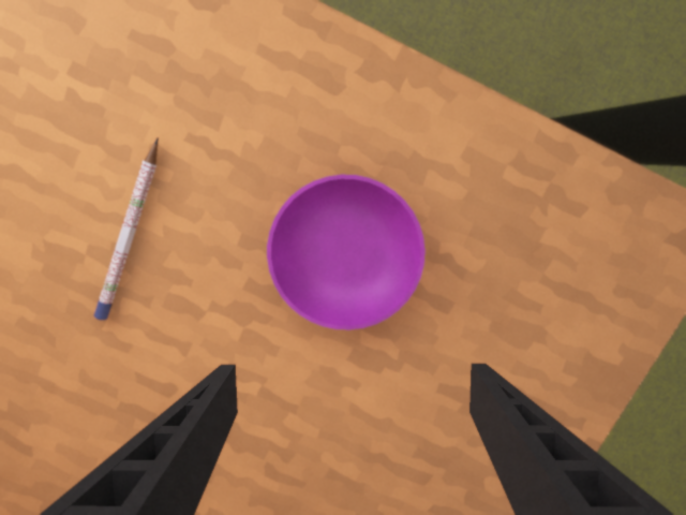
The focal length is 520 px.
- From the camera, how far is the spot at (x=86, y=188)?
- Roughly 0.396 m.
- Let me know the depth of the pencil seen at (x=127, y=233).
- Roughly 0.393 m.
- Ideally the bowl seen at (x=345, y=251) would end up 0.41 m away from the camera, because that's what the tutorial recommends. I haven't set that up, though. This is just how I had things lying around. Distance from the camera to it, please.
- Roughly 0.398 m.
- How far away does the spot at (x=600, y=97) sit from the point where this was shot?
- Roughly 1.168 m.
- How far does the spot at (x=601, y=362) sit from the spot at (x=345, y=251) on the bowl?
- Roughly 0.224 m.
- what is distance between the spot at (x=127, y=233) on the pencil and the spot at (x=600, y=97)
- Roughly 1.127 m.
